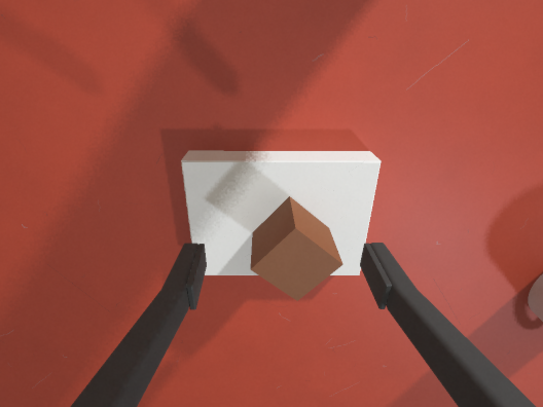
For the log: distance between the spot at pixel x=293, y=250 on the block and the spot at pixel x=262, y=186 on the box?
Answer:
0.046 m.
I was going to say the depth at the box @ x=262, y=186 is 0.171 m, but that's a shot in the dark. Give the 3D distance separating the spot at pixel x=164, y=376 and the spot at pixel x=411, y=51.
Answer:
0.359 m.
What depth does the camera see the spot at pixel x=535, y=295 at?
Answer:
0.25 m.
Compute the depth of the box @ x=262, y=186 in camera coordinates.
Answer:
0.178 m.
